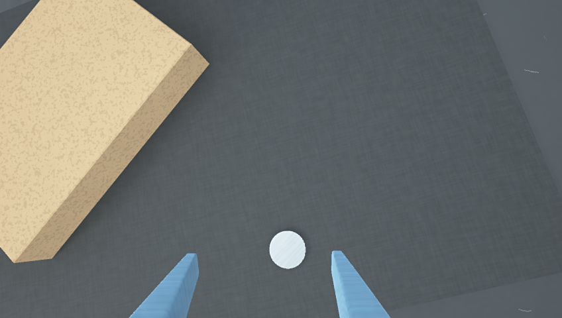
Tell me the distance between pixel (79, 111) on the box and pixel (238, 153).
Roughly 115 mm.
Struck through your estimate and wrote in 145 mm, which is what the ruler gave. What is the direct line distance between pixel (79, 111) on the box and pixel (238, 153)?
145 mm.
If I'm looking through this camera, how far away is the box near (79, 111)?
Roughly 325 mm.
